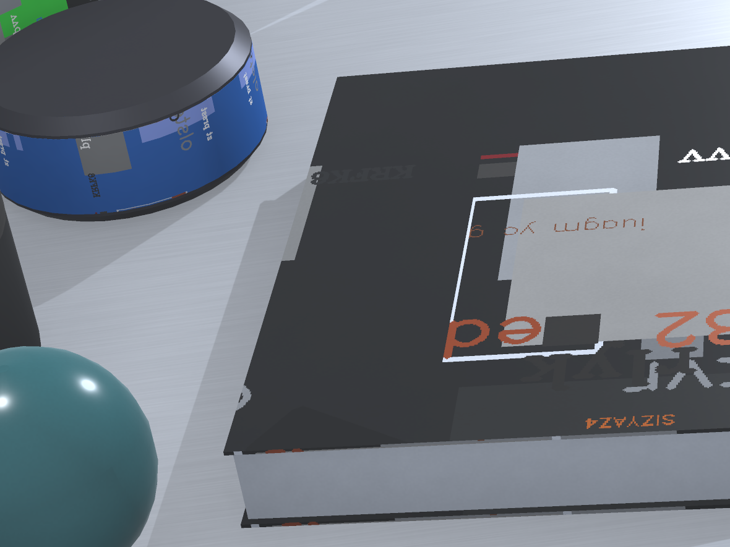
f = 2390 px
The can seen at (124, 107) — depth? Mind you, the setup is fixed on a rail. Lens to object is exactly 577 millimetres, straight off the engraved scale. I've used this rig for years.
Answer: 577 millimetres
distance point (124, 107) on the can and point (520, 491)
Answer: about 164 millimetres
